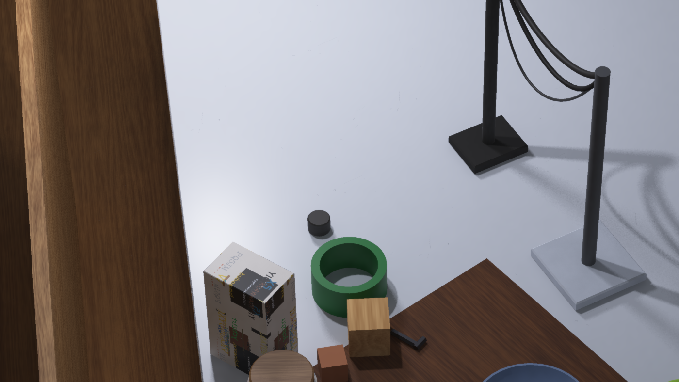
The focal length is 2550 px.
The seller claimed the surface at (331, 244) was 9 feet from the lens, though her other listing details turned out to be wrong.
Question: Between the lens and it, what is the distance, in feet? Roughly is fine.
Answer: 11 feet

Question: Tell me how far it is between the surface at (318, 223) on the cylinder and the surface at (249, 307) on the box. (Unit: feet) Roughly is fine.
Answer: 1 foot

